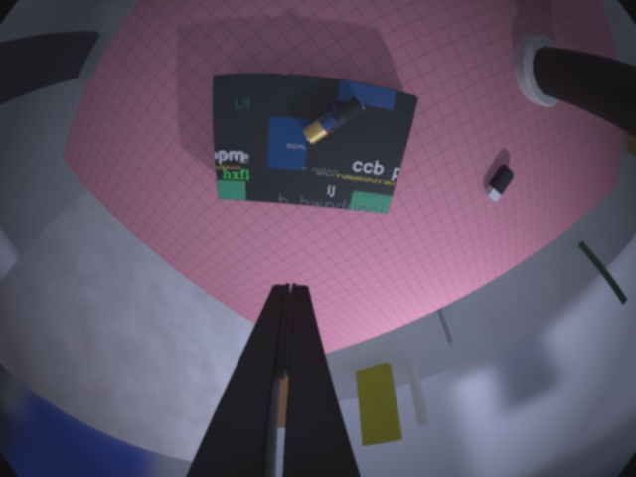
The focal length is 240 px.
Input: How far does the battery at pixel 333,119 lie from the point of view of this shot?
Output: around 16.4 centimeters
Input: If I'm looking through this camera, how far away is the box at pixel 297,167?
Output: around 20.3 centimeters
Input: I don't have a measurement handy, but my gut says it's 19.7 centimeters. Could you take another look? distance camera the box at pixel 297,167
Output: around 20.3 centimeters
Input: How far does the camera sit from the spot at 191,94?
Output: around 18.4 centimeters
